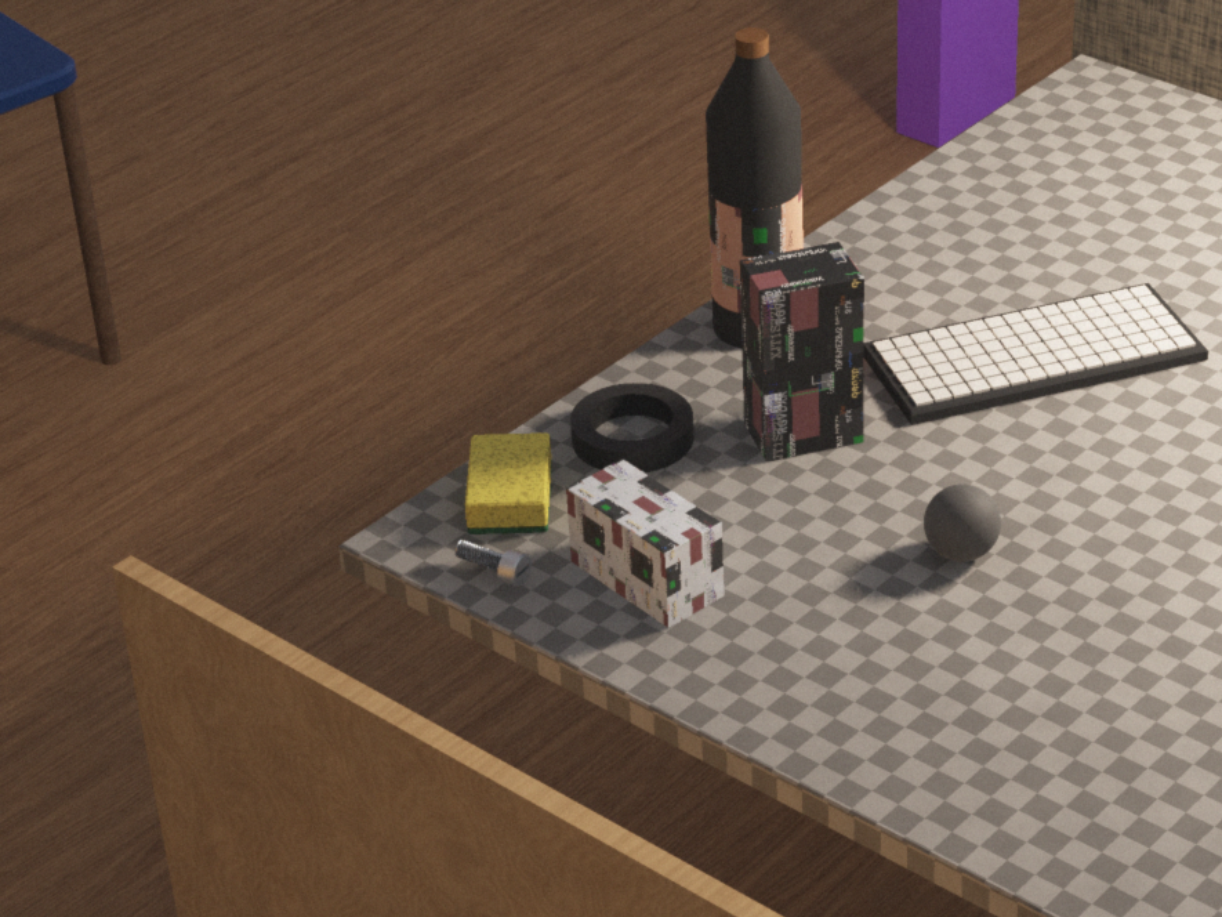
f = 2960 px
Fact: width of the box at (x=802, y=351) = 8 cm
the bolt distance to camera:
185 cm
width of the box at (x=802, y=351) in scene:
8 cm
